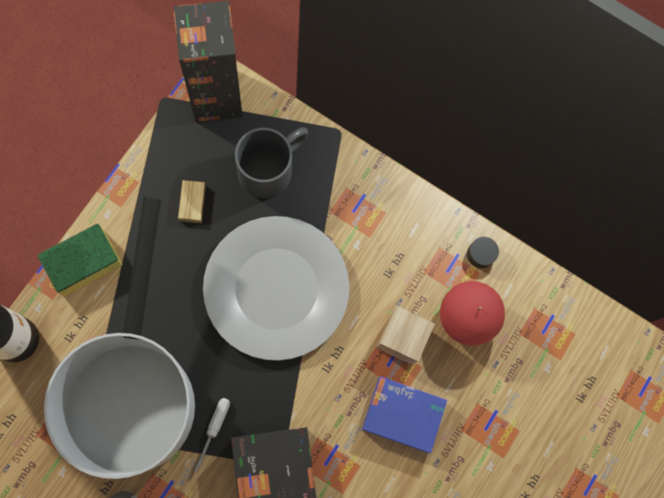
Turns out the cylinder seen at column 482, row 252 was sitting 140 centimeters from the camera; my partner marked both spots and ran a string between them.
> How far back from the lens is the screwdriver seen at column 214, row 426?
133.2 centimeters.
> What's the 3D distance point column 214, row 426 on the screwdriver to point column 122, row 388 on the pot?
I get 15.2 centimeters.
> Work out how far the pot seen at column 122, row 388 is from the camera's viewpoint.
The depth is 134.7 centimeters.
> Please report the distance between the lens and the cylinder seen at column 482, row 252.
The camera is 140 centimeters from the cylinder seen at column 482, row 252.
